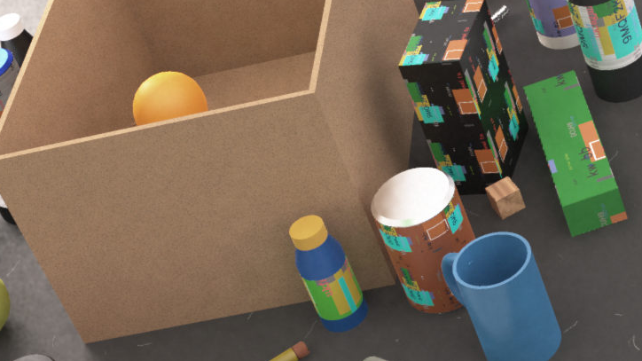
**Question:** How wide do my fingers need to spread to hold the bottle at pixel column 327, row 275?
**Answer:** approximately 4 cm

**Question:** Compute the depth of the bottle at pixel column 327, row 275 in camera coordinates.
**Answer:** approximately 157 cm

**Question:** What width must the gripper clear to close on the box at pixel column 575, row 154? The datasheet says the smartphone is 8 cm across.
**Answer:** approximately 5 cm

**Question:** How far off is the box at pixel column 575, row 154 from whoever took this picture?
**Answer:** approximately 165 cm

